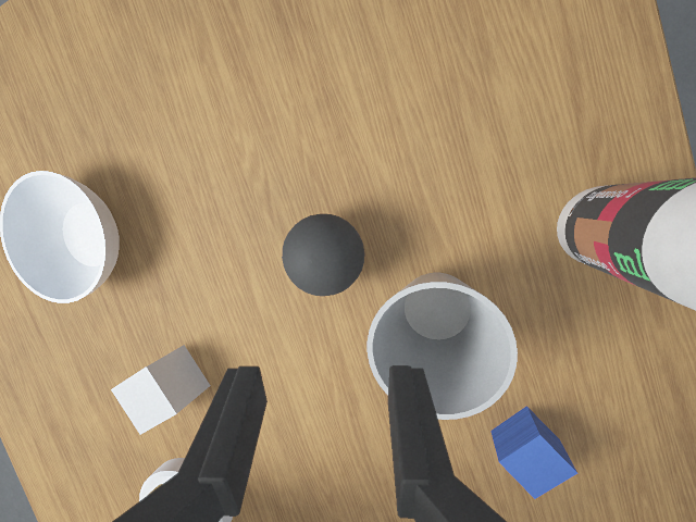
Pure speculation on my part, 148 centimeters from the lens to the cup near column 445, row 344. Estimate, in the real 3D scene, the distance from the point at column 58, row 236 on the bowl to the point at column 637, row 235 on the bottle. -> 42.3 centimeters
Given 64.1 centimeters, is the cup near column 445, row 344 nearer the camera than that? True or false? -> true
